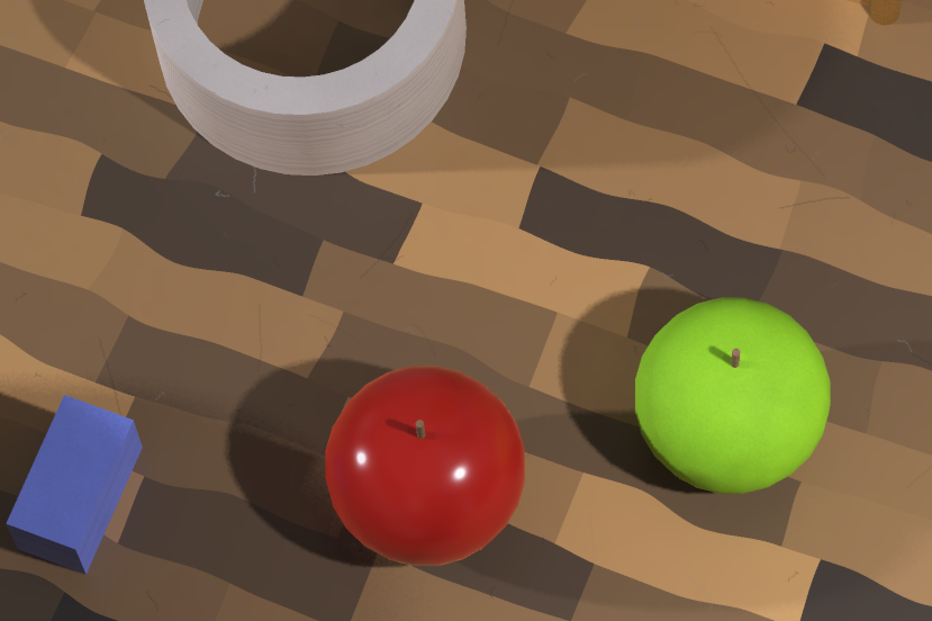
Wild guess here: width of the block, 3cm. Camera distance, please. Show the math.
True size ~ 3.0 cm
Opposite edges: (33, 465), (117, 503)
Size in pixels = sqrt((117 - 33)**2 + (503 - 465)**2) = 92 px
Focal length ~ 3960 px
Distance = focal length * true size / size in pixels = 3960 * 3.0 / 92 = 129.1 cm
